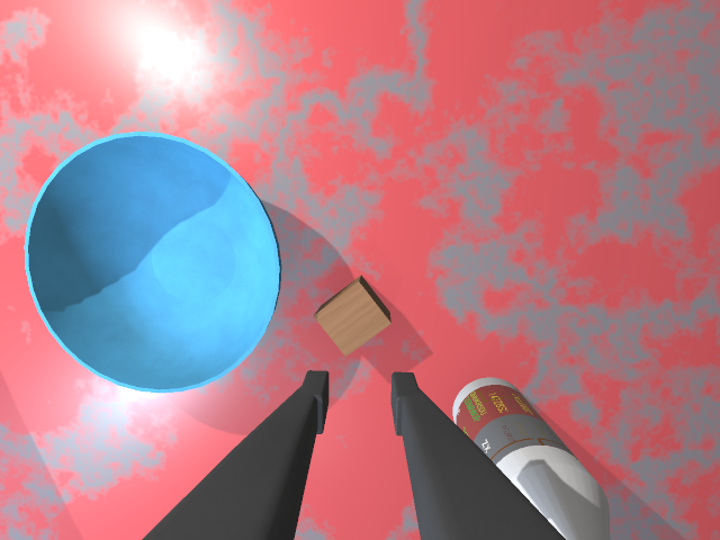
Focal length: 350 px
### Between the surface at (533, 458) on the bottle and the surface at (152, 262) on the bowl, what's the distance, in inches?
13.3 inches

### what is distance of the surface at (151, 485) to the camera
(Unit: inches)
13.9 inches

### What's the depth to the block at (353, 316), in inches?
11 inches

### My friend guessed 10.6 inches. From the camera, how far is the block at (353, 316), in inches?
11 inches

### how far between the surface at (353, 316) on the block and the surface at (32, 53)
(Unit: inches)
14.4 inches

